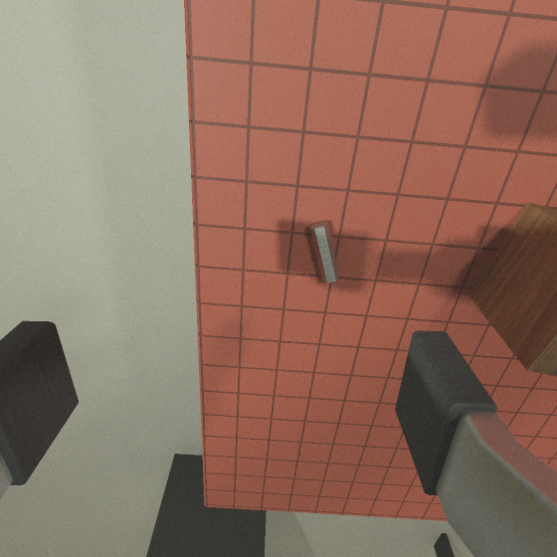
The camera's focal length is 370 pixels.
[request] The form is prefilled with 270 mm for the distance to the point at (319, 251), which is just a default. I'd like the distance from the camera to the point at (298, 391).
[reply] 251 mm.
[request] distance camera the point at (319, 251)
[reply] 186 mm.
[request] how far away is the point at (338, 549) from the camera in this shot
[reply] 2368 mm.
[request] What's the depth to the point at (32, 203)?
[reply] 1178 mm.
